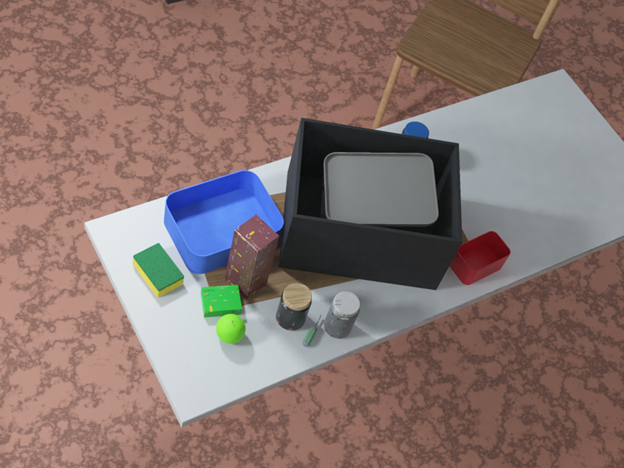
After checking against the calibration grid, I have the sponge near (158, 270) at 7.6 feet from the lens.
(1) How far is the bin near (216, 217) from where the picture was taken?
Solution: approx. 8.1 feet
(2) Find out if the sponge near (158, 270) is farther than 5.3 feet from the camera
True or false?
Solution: true
